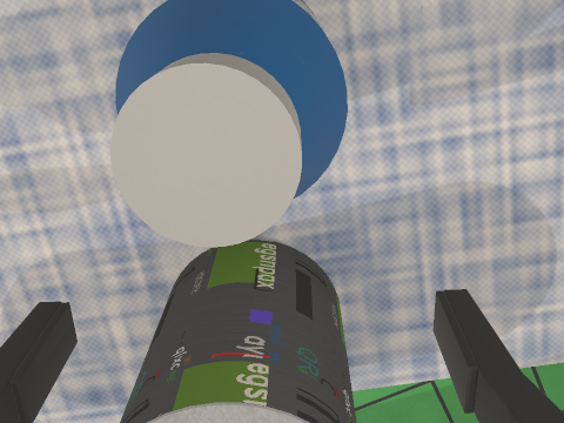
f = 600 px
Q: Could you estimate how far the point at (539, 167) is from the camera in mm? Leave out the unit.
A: 235
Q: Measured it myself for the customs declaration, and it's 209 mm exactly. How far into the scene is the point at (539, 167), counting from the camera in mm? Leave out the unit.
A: 209
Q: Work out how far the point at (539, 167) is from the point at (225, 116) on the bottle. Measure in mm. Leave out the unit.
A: 162
